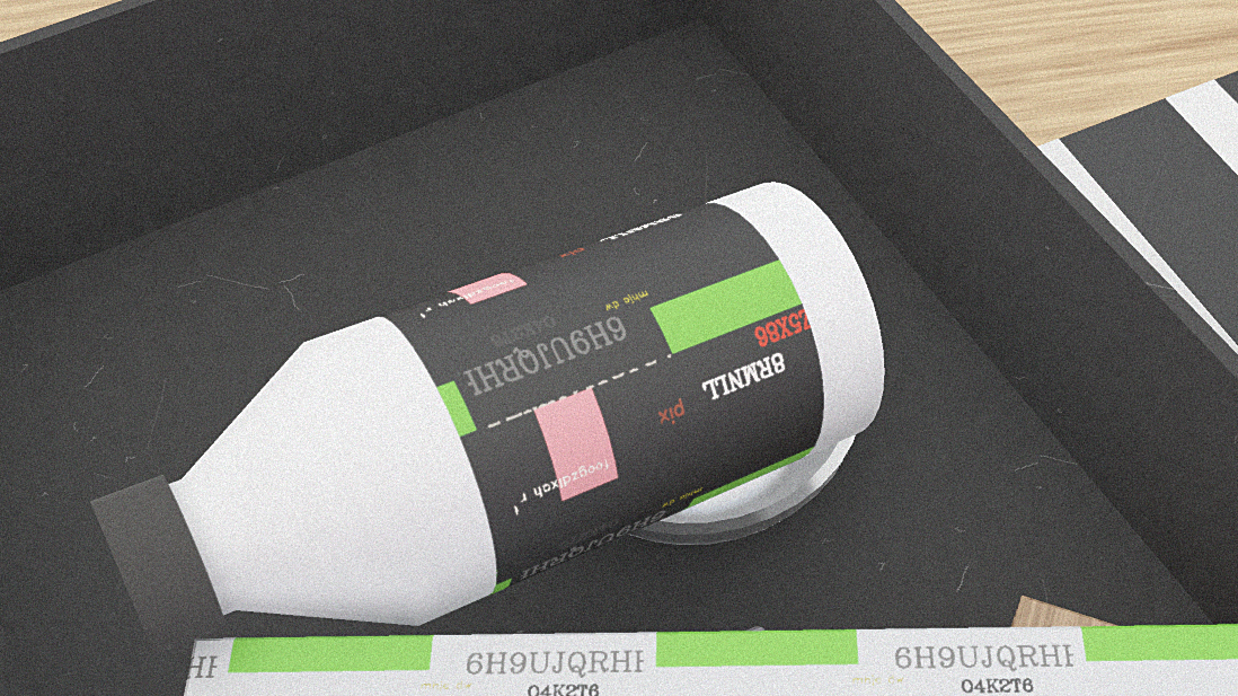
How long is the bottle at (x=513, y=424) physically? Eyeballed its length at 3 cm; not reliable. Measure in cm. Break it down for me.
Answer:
Distance from the camera ≈ 27.0 cm
Opposite edges: (125, 583), (860, 273)
Apparent size = √((860 - 125)² + (583 - 273)²) = 798 px
Focal length ≈ 1460 px
Actual size = distance from the camera · apparent size / focal length = 27.0 · 798 / 1460 = 14.8 cm
